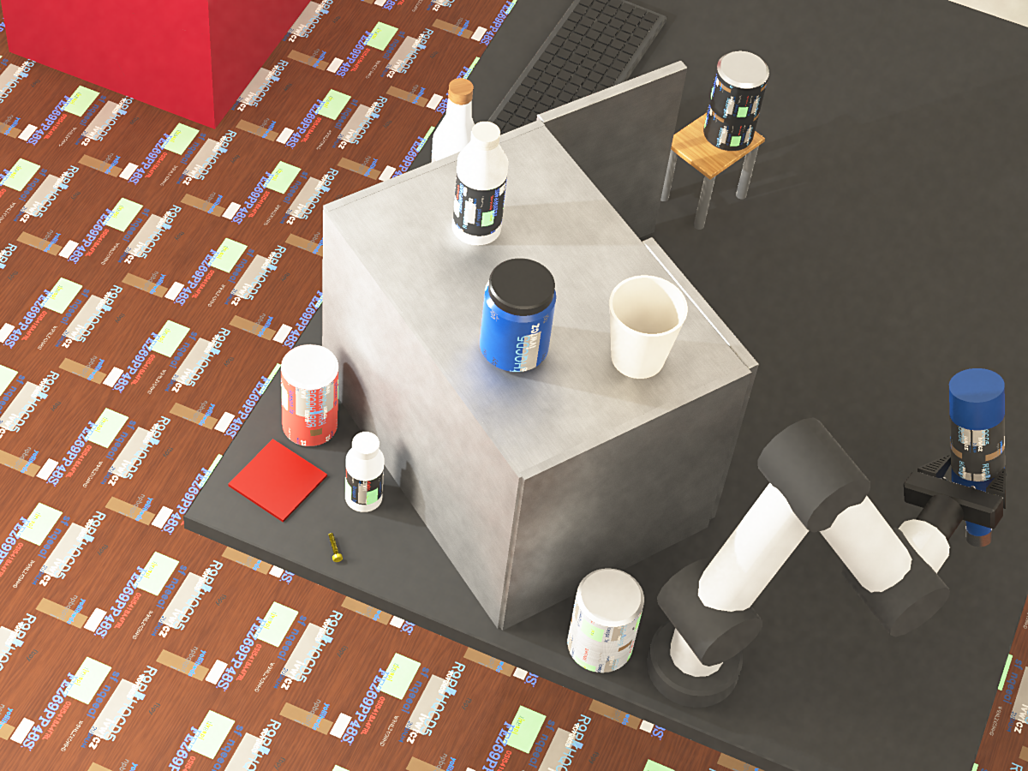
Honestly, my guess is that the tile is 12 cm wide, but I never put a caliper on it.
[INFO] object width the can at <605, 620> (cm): 7
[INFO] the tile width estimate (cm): 8
